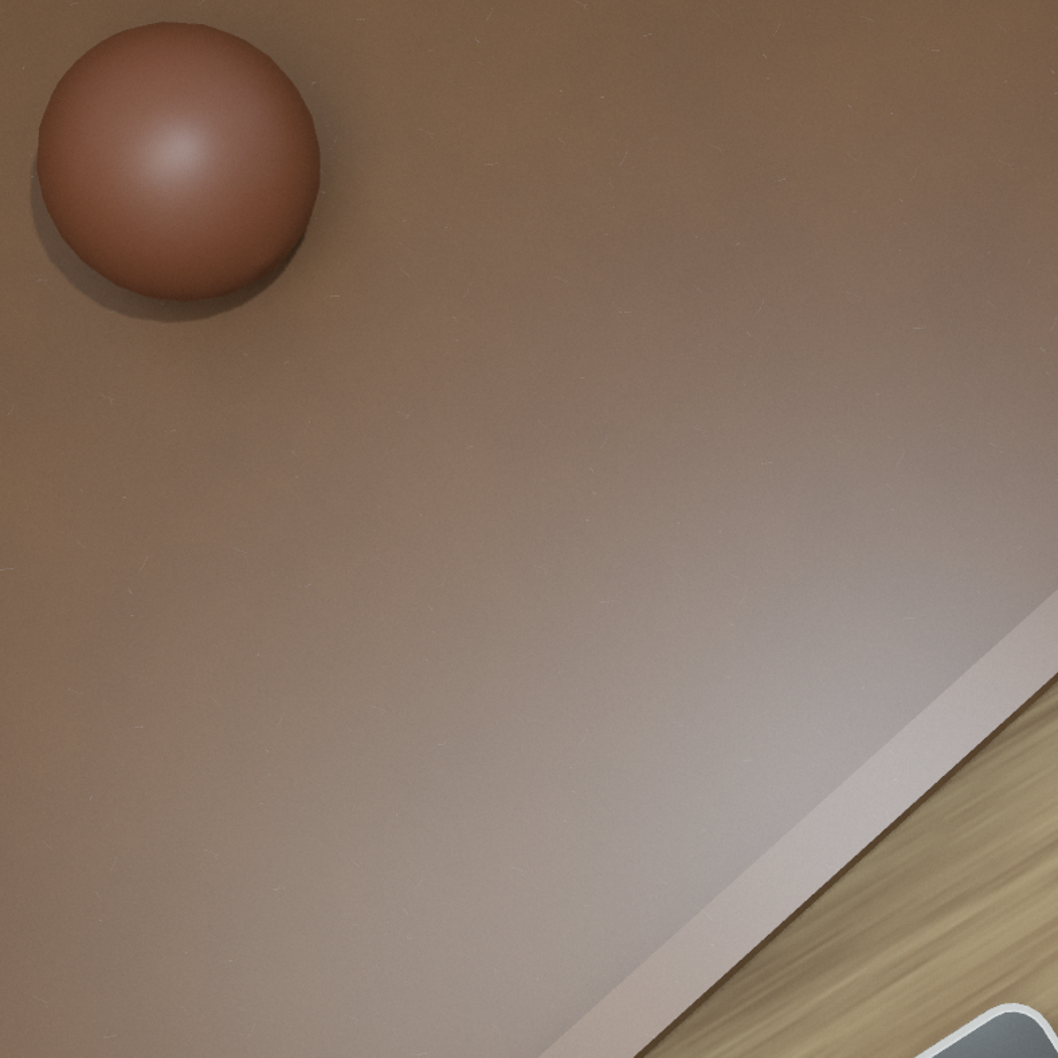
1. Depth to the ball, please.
It's about 0.576 m away.
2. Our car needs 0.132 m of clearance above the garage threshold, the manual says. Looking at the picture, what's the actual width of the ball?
Approximately 0.065 m.
